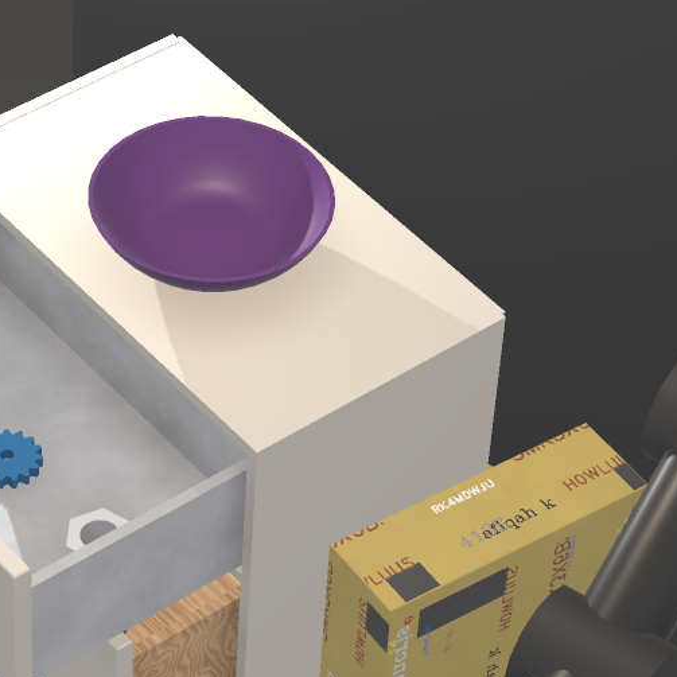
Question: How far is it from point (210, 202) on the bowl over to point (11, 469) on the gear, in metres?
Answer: 0.21

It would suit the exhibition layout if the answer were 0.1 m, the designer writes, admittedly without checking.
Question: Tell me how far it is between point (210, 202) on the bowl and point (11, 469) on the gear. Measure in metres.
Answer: 0.21

